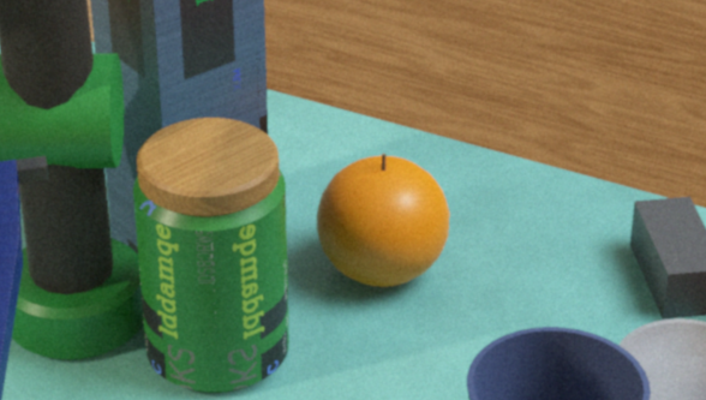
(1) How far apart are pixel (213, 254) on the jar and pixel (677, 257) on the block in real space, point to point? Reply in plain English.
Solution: Around 269mm, point to point.
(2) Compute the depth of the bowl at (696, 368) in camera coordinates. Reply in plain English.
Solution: Roughly 978mm.
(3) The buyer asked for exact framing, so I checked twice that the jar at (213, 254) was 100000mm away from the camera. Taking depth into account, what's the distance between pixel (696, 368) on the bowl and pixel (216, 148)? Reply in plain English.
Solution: The distance is about 282mm.
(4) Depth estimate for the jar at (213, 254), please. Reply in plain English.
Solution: About 909mm, going by the photo. Is 100000mm a typo?
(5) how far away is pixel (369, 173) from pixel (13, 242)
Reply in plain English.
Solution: Approximately 348mm.
